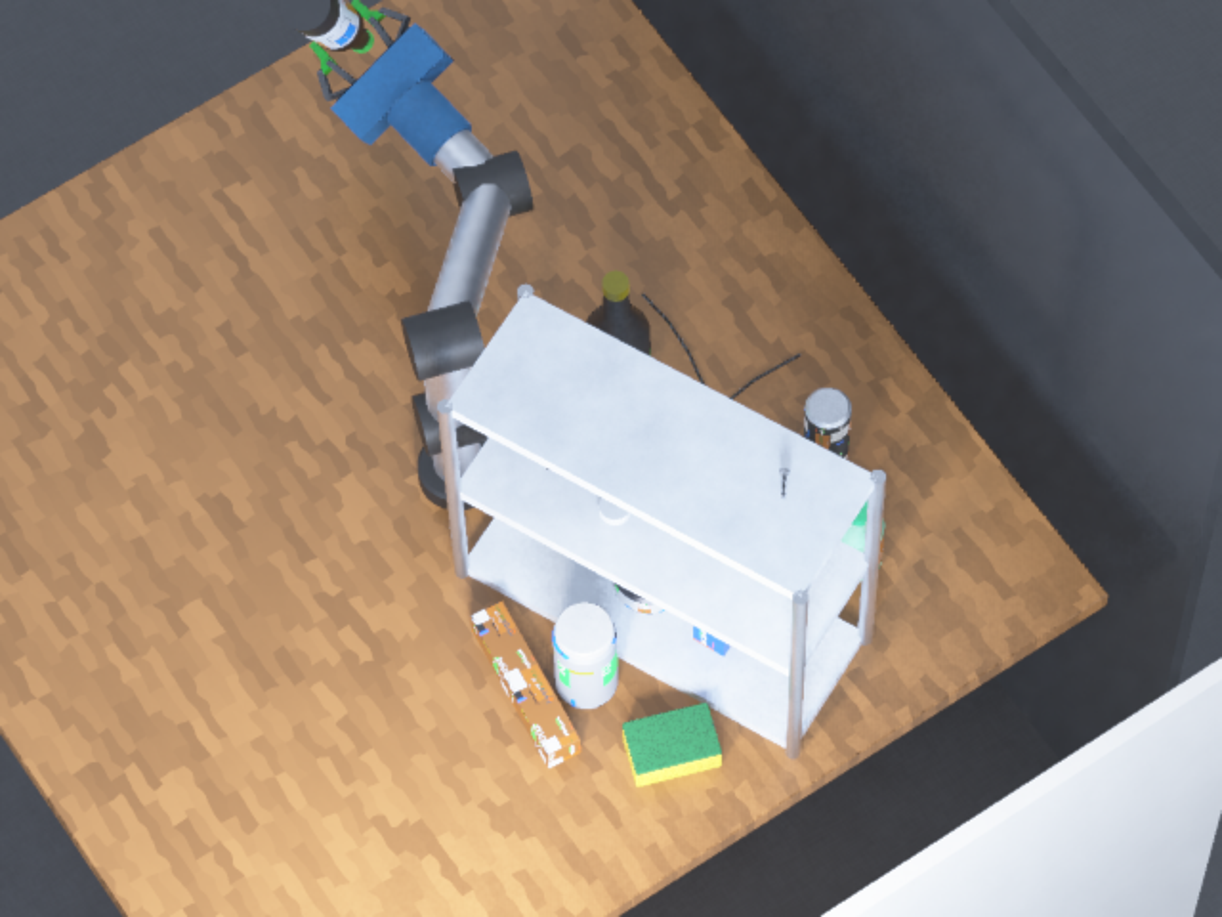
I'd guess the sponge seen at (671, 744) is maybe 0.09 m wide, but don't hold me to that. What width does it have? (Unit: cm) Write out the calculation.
Distance: about 523.0 cm
Opposite edges: (629, 755), (714, 733)
Size in pixels = sqrt((714 - 629)^2 + (755 - 733)^2) = 88 px
Focal length: about 4650 px
True size = distance * size in pixels / focal length = 523.0 * 88 / 4650 = 9.9 cm
